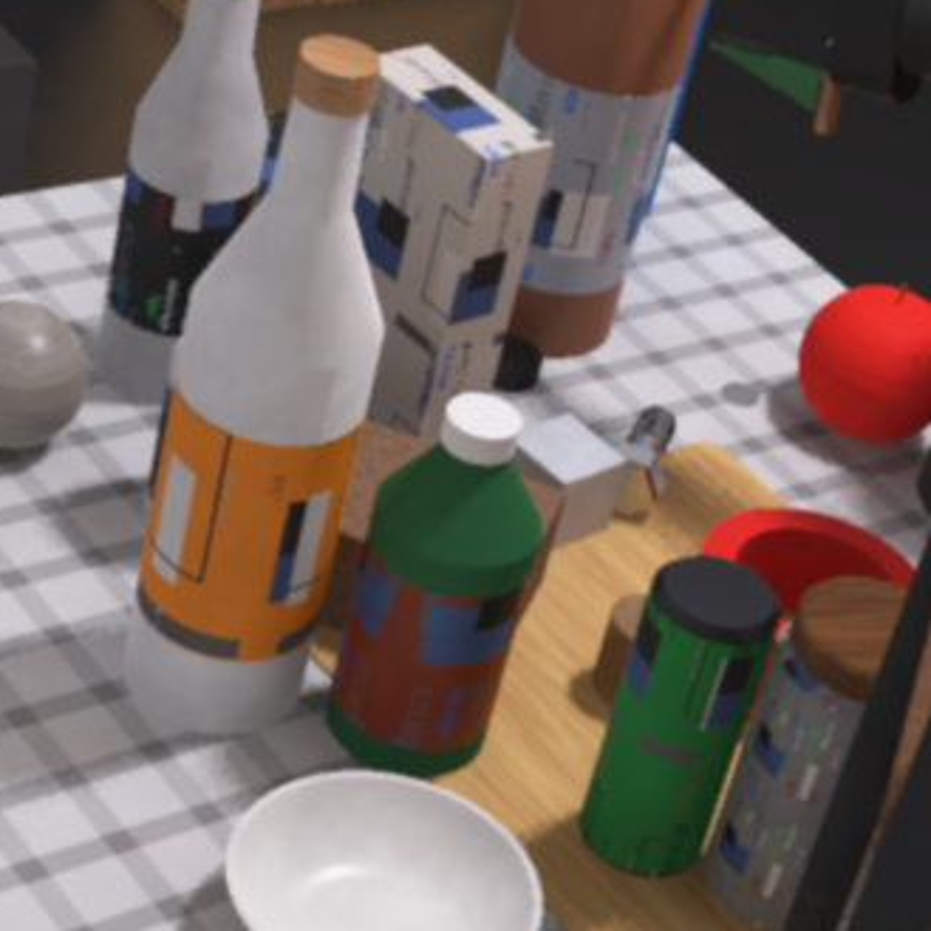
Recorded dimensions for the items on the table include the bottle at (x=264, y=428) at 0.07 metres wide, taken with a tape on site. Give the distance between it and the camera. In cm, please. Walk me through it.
Real span ≈ 7.0 cm (as stated)
Endpoints: (180, 367), (366, 402)
Span in the image = √((366 − 180)² + (402 − 367)²) = 189 px
Focal length ≈ 3020 px
Depth = focal length × real span / span in the image = 3020 × 7.0 / 189 = 111.9 cm
